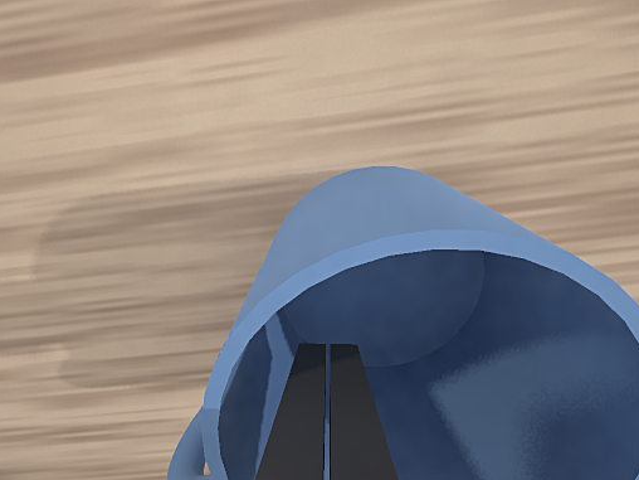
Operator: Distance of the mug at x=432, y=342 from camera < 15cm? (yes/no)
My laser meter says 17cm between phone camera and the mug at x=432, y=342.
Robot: No.
